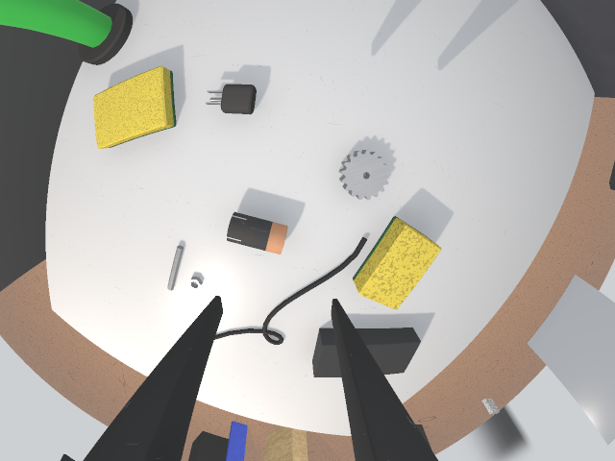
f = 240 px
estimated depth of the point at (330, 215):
27.9 cm
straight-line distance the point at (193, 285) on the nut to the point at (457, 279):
38.6 cm
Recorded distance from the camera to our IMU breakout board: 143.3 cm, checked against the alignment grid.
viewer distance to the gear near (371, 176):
25 cm
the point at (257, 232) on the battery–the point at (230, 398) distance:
38.2 cm
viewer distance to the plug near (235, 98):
20.6 cm
